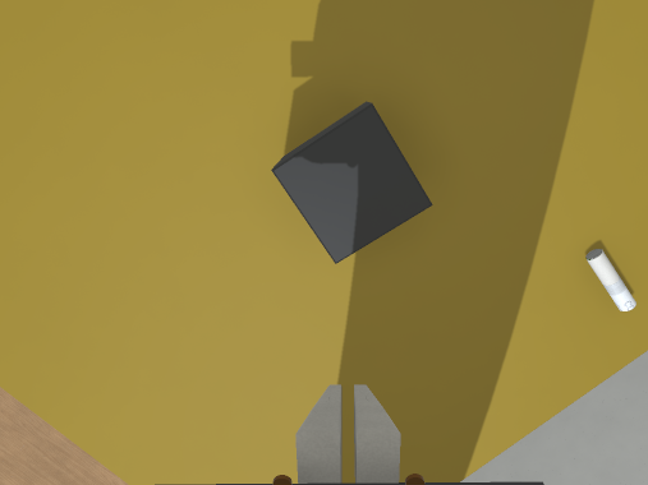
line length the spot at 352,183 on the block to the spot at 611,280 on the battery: 7.1 inches.
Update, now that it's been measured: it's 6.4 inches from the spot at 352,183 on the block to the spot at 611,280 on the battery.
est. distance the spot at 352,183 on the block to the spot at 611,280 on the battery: 6.4 inches.
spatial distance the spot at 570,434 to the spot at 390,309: 18.3 inches.
